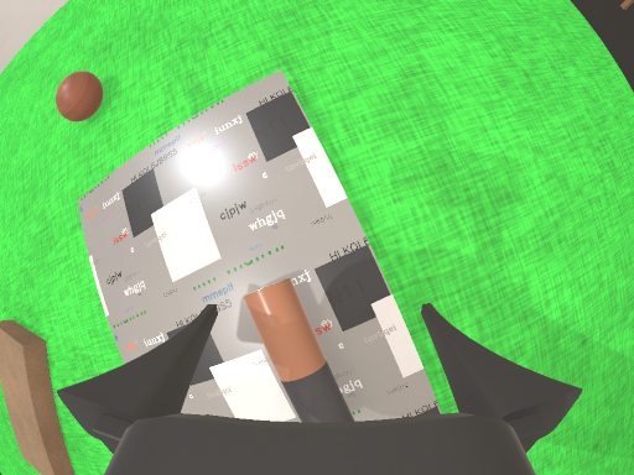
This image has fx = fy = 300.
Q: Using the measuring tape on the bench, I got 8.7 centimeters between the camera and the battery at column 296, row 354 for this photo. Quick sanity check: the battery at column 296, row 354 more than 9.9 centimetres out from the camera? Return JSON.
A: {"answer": false}
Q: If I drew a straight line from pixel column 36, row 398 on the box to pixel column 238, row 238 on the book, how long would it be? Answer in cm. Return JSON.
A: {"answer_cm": 19.9}
